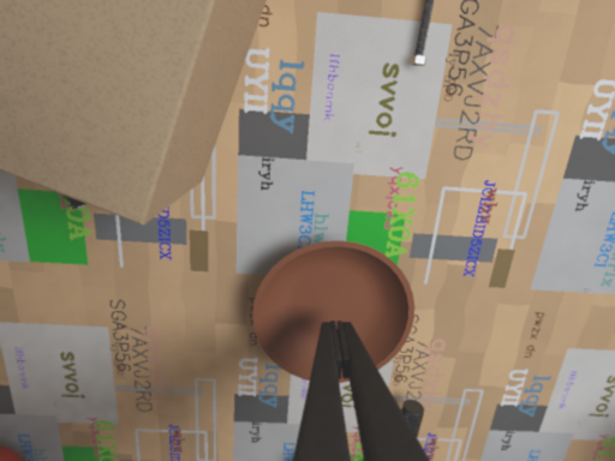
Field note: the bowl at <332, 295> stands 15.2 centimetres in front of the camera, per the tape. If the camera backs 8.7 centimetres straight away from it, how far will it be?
Going by the figure you gave, it's 23.9 centimetres.
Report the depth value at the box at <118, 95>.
Depth: 7.5 centimetres.
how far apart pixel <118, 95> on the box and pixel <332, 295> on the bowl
It comes to 10.7 centimetres.
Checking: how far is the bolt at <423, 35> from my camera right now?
That's 12.2 centimetres.
